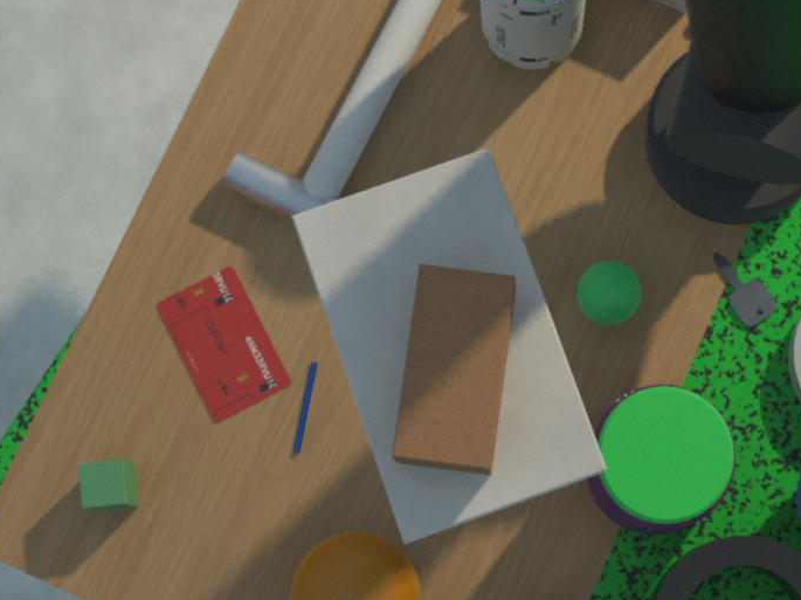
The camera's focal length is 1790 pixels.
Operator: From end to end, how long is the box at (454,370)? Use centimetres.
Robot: 9.2
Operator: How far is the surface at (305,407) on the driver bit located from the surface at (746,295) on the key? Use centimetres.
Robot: 28.6
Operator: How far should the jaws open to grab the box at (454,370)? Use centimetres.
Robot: 4.6
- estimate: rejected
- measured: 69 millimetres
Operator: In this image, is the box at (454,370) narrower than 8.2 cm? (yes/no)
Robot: Yes
